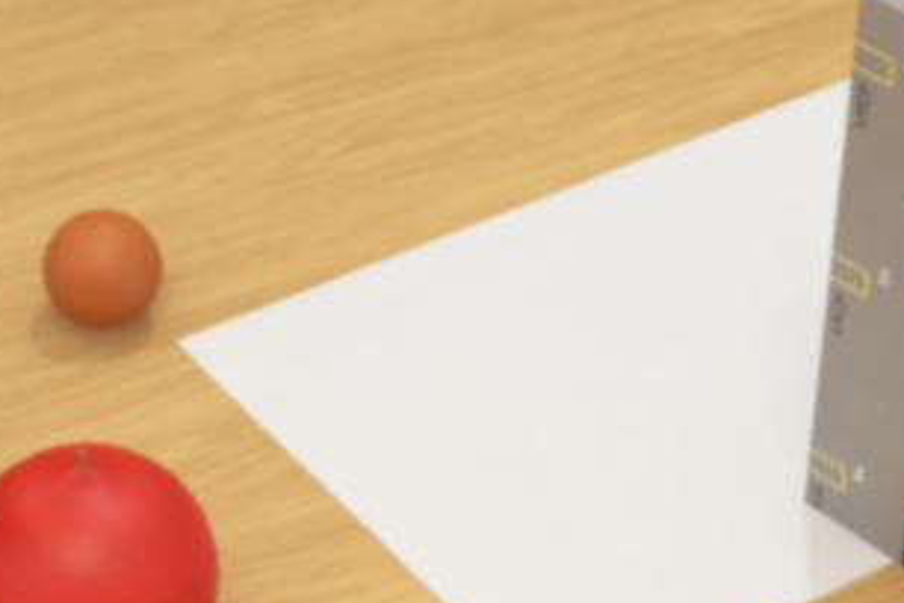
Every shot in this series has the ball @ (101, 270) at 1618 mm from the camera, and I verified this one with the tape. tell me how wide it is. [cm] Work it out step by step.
Depth = 161.8 cm (as stated)
Edge pixels: (42, 270), (161, 270)
Apparent size = 161 - 42 = 119 px
Focal length ≈ 3380 px
Physical size = depth × apparent size / focal length = 161.8 × 119 / 3380 = 5.7 cm
